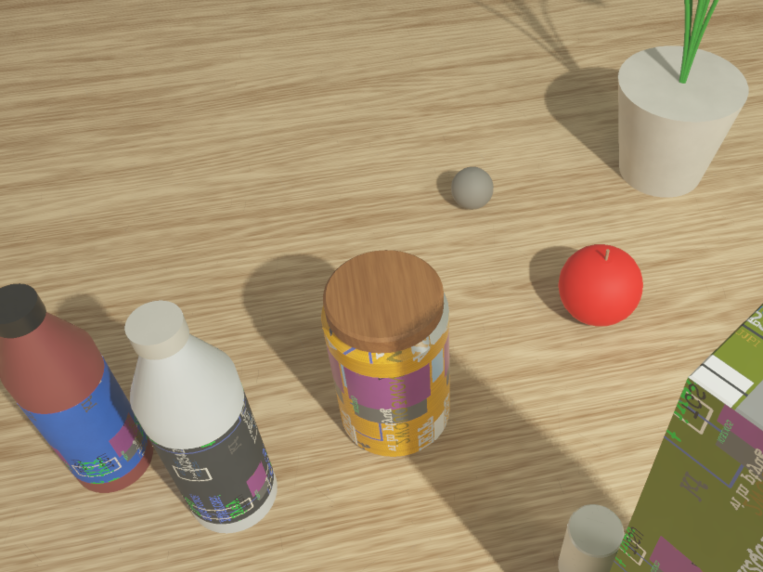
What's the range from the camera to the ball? around 72.5 cm
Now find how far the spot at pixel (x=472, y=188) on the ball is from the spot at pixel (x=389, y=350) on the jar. around 27.9 cm
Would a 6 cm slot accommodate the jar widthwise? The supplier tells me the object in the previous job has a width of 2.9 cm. nope
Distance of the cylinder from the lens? around 48.1 cm
